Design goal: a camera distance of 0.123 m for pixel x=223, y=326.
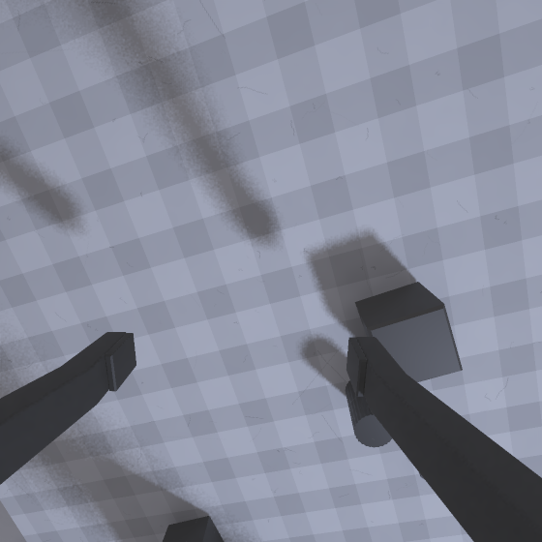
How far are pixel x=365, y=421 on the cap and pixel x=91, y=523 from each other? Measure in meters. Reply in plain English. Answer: It's about 0.199 m.
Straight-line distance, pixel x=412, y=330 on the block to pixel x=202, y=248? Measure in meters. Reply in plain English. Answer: Estimated: 0.098 m.
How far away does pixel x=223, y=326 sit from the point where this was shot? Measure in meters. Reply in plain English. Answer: I'd estimate 0.165 m.
